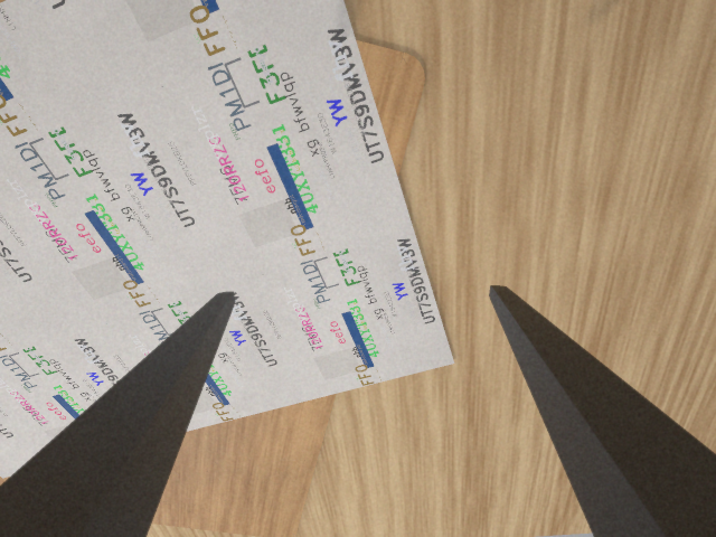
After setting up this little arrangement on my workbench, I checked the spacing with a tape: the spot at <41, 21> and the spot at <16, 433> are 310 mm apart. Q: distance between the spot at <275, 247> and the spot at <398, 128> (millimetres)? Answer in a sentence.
I get 100 mm.
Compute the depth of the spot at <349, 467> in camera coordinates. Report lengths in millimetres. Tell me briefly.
361 mm.
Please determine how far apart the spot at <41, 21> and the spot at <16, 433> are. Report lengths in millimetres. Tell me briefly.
310 mm
